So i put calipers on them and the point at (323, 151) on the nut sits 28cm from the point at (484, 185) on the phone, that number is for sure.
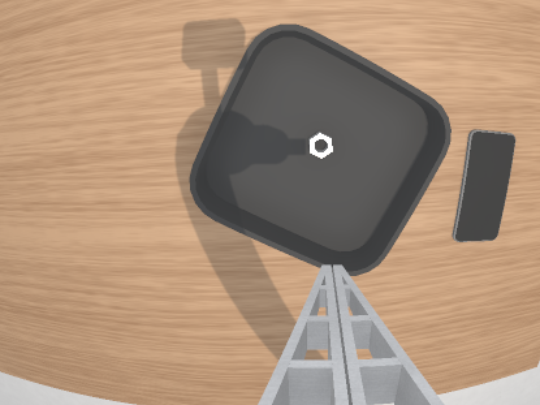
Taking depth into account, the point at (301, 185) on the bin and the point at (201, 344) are 37cm apart.
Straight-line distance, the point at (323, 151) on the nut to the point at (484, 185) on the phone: 28cm.
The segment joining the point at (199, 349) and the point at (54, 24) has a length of 65cm.
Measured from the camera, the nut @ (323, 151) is 51cm away.
